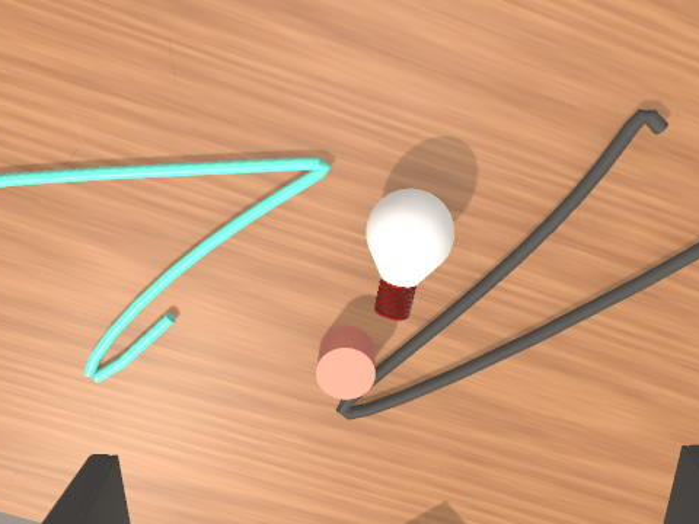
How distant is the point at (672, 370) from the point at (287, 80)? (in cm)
19.4
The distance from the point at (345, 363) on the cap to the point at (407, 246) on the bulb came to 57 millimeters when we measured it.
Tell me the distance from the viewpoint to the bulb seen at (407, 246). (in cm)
20.7
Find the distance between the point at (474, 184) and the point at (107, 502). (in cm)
16.6
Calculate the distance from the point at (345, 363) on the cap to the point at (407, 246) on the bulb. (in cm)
5.7
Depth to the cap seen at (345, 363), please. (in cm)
23.7
